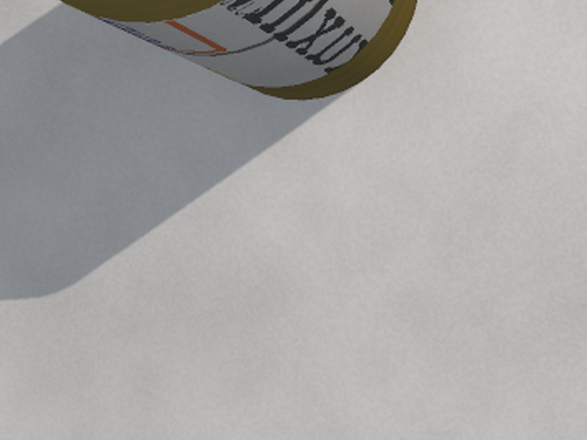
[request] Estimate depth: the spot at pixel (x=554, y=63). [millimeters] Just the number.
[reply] 151
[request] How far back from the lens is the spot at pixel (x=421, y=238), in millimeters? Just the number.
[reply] 158
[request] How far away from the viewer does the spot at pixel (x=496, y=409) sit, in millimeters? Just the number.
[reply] 153
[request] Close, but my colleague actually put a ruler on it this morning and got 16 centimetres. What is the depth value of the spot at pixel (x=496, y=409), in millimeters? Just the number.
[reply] 160
